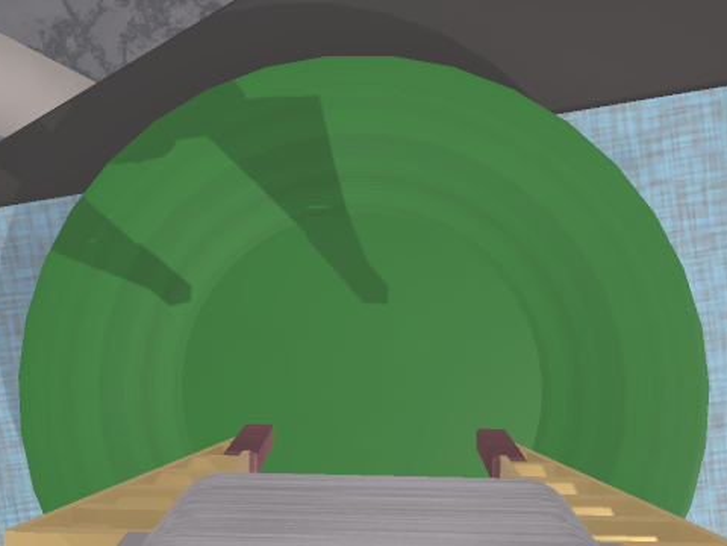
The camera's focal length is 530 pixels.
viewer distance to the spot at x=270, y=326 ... 0.21 m.
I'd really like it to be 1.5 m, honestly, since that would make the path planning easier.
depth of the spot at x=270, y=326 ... 0.21 m.
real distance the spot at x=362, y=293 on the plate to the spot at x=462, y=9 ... 0.116 m.
